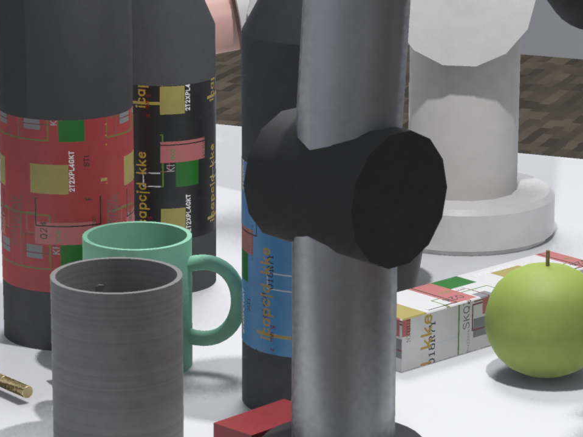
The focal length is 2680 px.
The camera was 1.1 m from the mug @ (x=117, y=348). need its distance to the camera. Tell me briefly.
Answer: That's 1.1 m.
